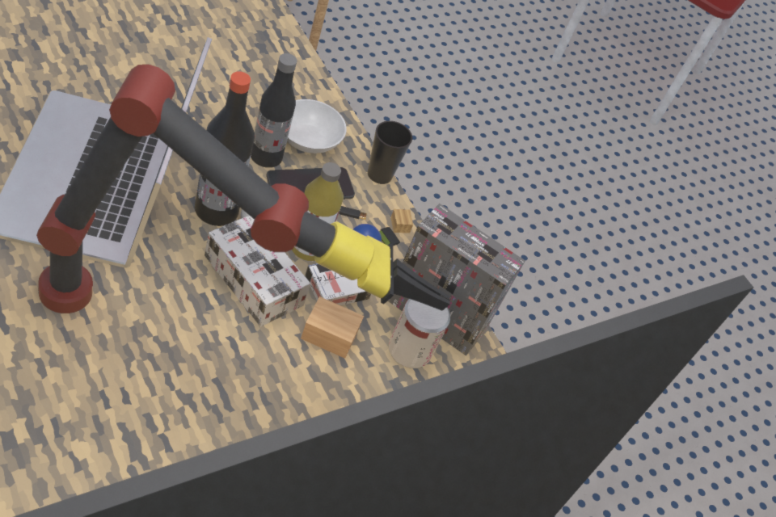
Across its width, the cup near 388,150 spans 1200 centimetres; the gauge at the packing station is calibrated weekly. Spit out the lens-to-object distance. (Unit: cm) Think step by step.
1200 centimetres can't be right, so I'll go by the picture.
Real size ≈ 5.8 cm
Endpoints: (373, 145), (401, 159)
Size in the image = √((401 - 373)² + (159 - 145)²) = 31 px
Focal length ≈ 1020 px
Depth = focal length · real size / size in the image = 1020 · 5.8 / 31 = 190.8 cm
